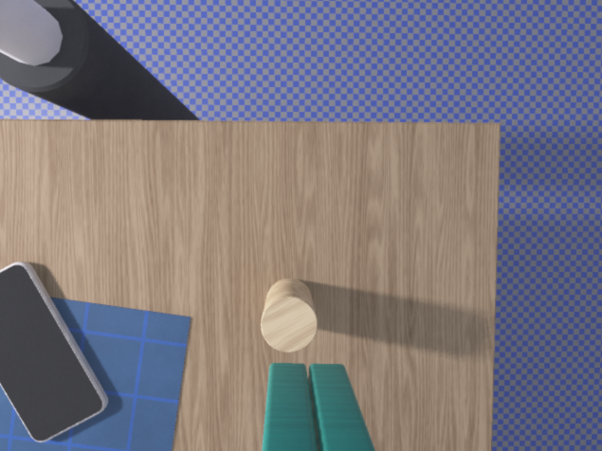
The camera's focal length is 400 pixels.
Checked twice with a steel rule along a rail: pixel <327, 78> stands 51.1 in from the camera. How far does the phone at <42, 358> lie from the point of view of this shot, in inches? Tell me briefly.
That's 17.1 in.

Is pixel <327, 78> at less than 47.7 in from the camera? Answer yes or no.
No.

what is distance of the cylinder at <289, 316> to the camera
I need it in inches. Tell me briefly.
It's 14.2 in away.

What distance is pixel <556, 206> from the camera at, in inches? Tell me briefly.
That's 52.8 in.

